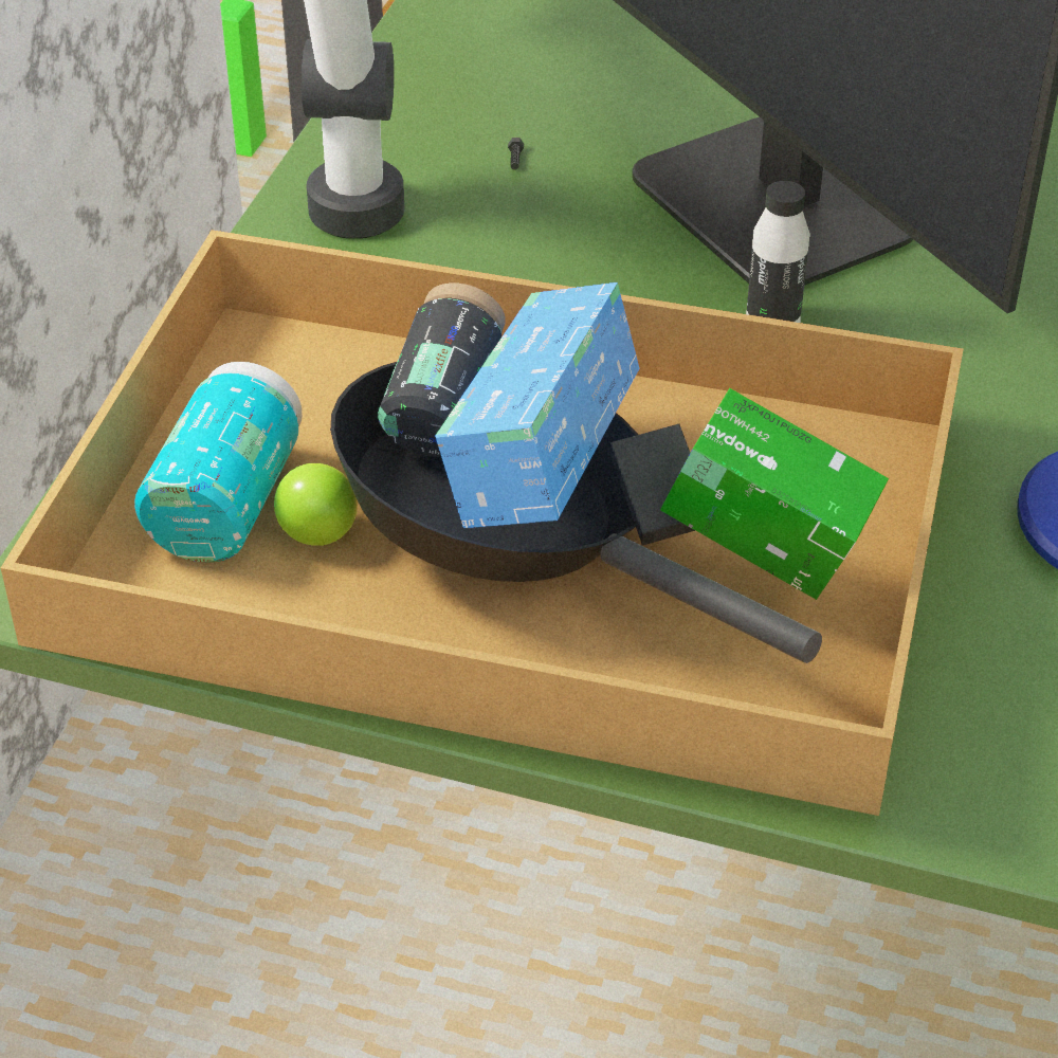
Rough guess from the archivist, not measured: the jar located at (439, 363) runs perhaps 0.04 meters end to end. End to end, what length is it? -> close to 0.13 meters
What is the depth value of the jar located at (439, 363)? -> It's 1.55 meters away.
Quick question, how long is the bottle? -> around 0.11 meters
